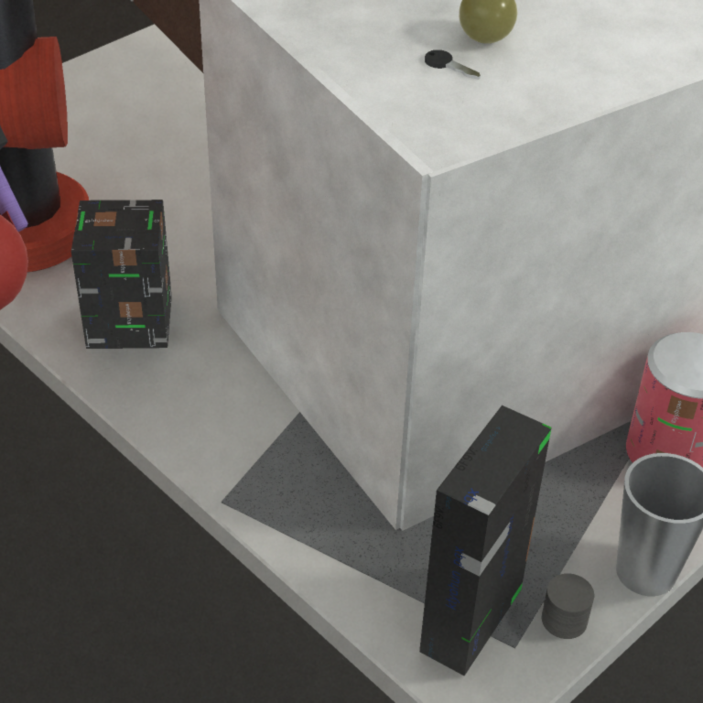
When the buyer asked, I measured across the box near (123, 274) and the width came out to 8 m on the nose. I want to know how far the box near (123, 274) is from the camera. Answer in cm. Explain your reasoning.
8 m can't be right, so I'll go by the picture.
Actual size ≈ 8.0 cm
Opposite edges: (75, 275), (168, 272)
Apparent size = √((168 − 75)² + (275 − 272)²) = 93 px
Focal length ≈ 1330 px
Distance = focal length × actual size ÷ apparent size = 1330 × 8.0 ÷ 93 = 114.4 cm
